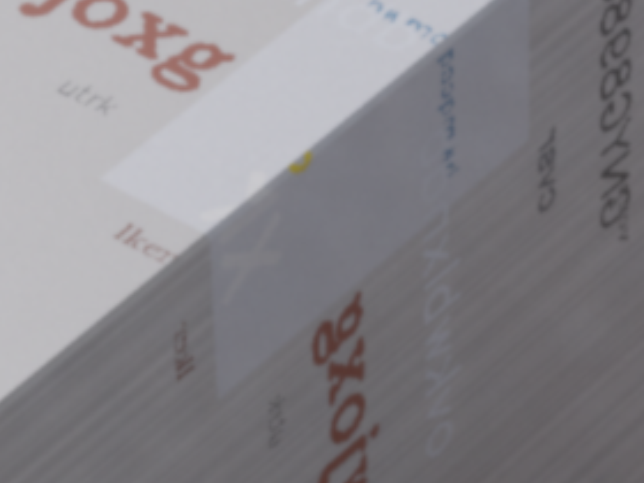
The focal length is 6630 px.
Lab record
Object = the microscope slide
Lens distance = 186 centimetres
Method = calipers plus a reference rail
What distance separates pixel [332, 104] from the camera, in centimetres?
83.7 cm.
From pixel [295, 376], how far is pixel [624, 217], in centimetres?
7.3 cm.
